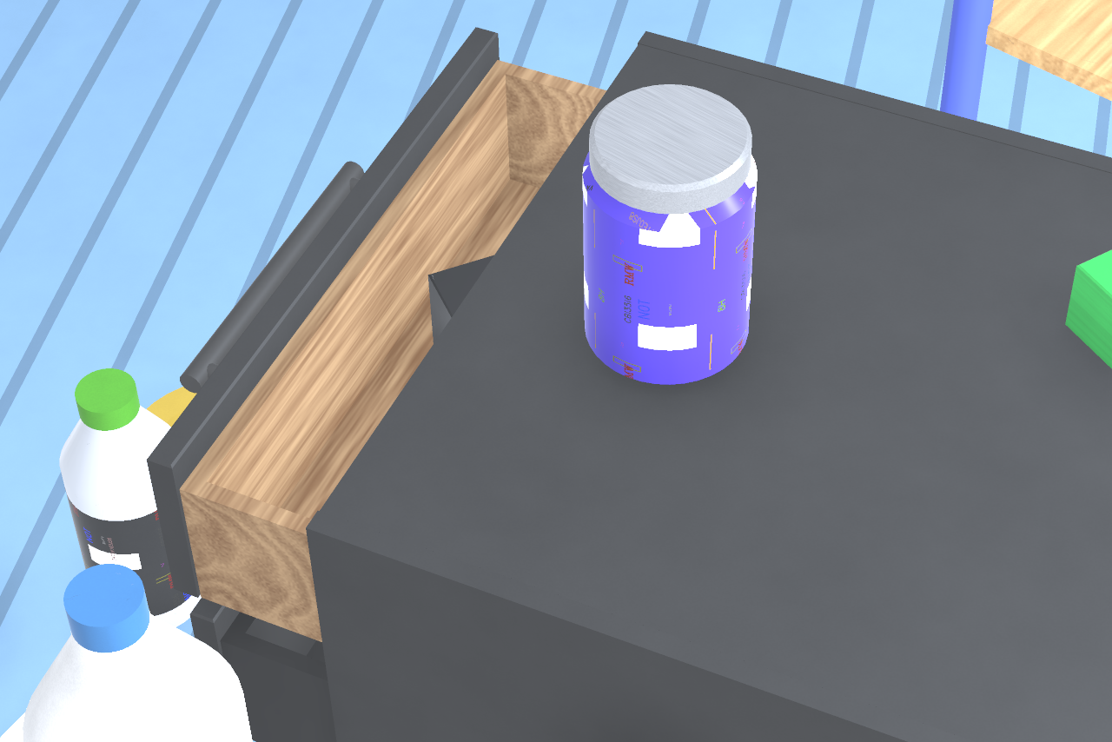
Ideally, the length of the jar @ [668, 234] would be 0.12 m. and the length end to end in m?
I make the jar @ [668, 234] about 0.121 m.
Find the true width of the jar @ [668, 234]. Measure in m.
It measures about 0.066 m.
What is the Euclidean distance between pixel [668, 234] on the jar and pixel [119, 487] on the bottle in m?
My estimate is 0.401 m.
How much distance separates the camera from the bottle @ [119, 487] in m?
The bottle @ [119, 487] sits about 1.2 m away.
